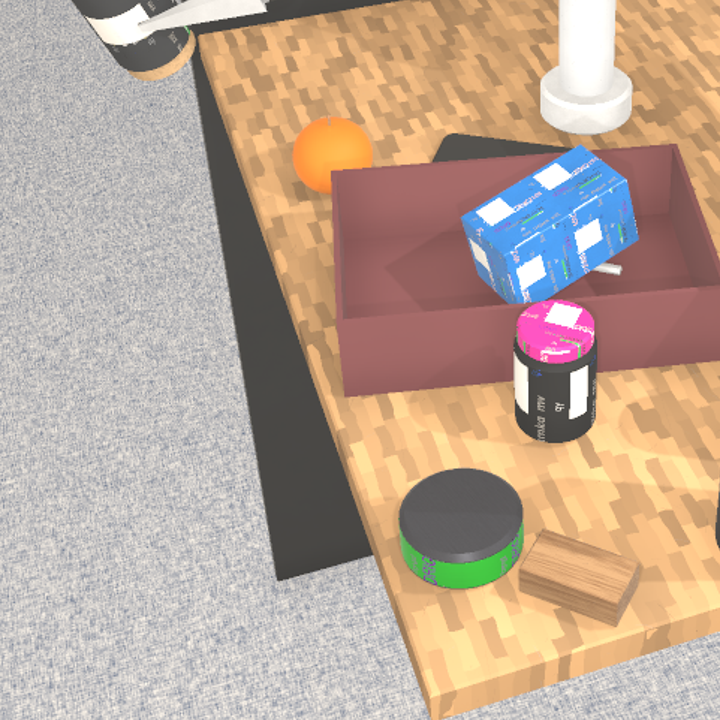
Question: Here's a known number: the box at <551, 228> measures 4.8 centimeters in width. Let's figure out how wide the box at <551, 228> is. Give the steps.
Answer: True size ≈ 4.8 cm (as stated)
No estimate is needed, so the answer is 4.8 cm.
